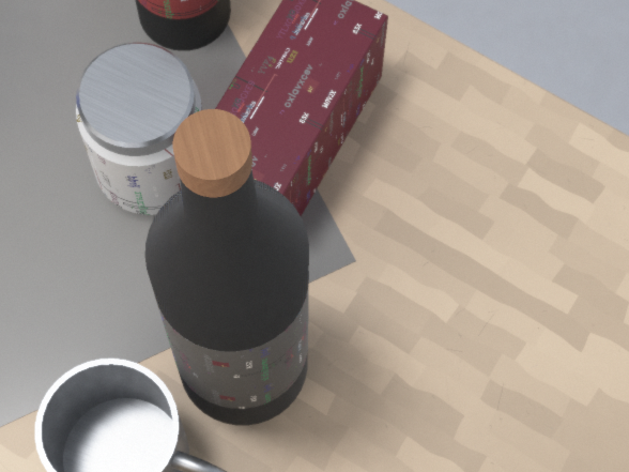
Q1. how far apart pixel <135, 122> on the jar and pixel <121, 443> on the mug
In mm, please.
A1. About 184 mm.

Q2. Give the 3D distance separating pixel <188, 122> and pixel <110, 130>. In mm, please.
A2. I get 233 mm.

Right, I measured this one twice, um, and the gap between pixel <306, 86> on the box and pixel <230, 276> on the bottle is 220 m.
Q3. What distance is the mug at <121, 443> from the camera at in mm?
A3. The mug at <121, 443> sits about 788 mm away.

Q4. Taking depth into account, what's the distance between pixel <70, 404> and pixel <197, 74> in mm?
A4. 237 mm

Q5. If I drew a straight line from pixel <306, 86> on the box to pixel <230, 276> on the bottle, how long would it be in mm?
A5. I think there's been a mix-up: it looks like 220 mm, not 220 m.

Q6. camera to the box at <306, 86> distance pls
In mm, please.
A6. Close to 790 mm.

